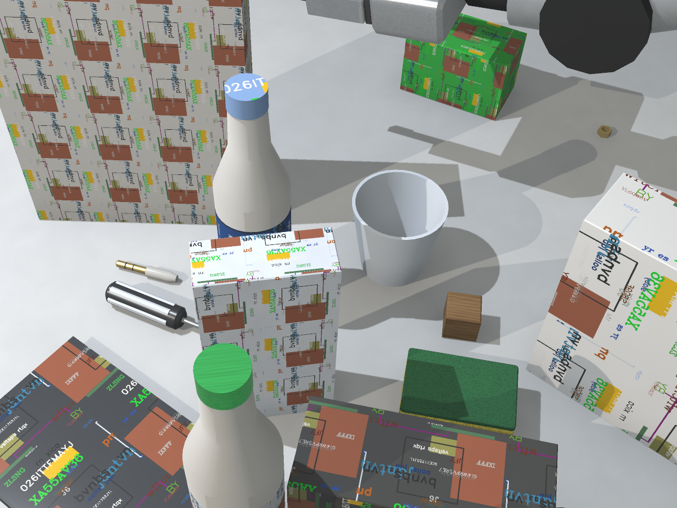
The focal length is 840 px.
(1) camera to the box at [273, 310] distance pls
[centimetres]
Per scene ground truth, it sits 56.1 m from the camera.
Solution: About 56.1 centimeters, going by the photo. Is 56.1 m a typo?
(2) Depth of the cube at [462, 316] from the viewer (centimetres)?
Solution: about 70.3 centimeters
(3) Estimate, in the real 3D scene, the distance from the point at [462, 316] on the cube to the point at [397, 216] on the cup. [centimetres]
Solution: about 12.3 centimeters
